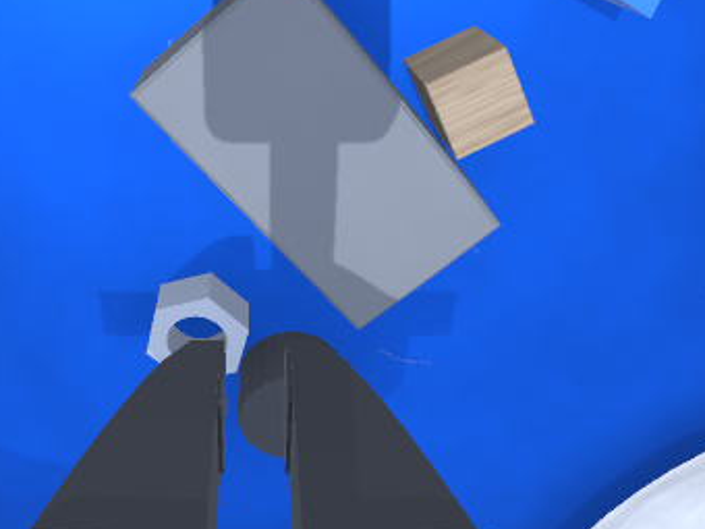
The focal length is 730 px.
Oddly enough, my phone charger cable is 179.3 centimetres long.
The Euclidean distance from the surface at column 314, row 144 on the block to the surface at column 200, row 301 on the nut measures 7.1 centimetres.
